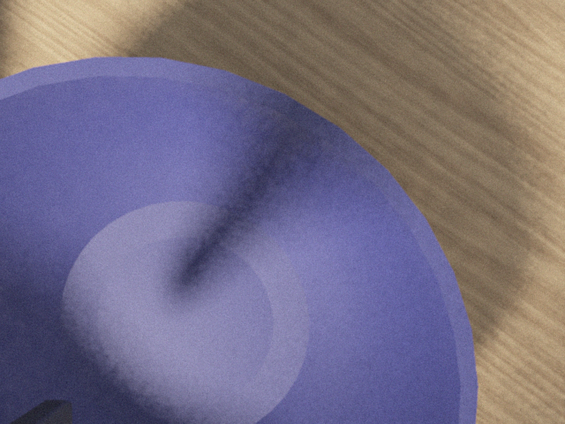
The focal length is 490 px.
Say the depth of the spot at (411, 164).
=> 12.6 centimetres.
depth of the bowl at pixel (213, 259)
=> 12.6 centimetres.
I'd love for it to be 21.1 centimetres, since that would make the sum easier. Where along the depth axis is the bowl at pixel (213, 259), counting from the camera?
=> 12.6 centimetres.
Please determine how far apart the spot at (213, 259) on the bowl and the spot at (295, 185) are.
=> 3.2 centimetres.
